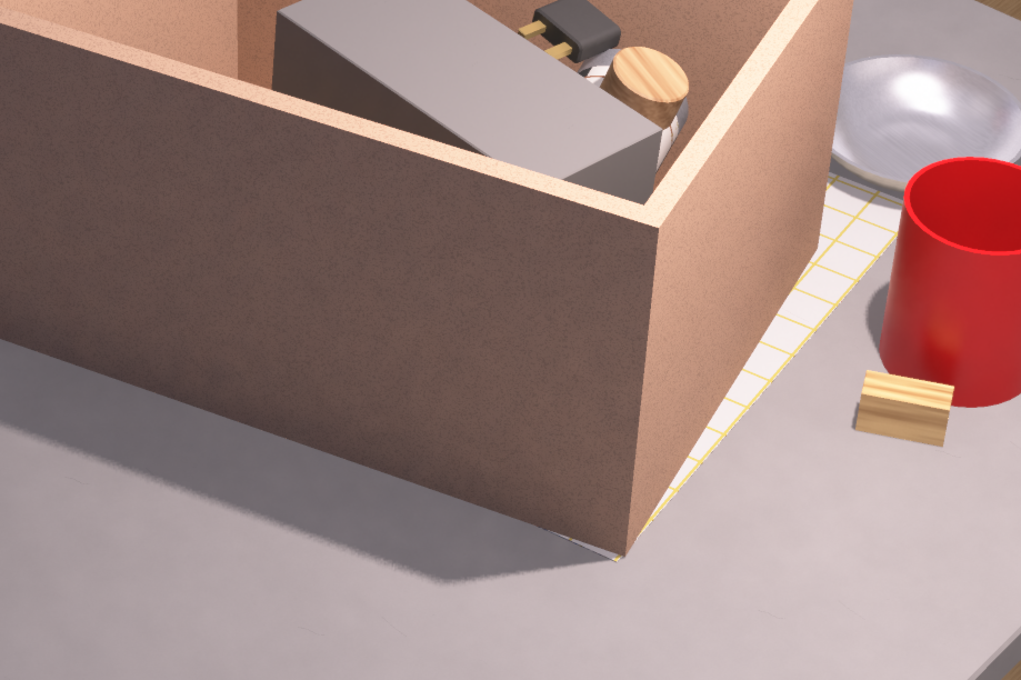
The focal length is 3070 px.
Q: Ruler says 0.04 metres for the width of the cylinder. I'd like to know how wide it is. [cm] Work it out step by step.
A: Real size ≈ 4.0 cm (your figure)
There's nothing to calculate: the width is 4.0 cm.
